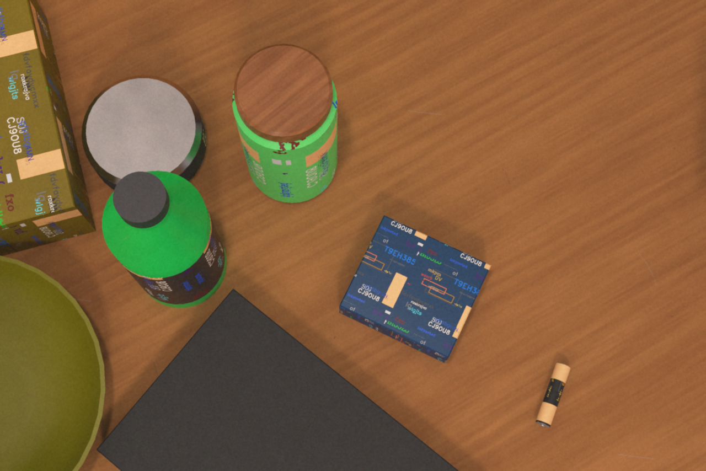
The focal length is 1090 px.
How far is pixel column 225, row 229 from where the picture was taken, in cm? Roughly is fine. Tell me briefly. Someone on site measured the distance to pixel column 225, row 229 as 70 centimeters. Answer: According to the information above, 70 centimeters.
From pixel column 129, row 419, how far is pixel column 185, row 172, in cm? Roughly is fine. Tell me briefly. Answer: Straight line: 16 centimeters.
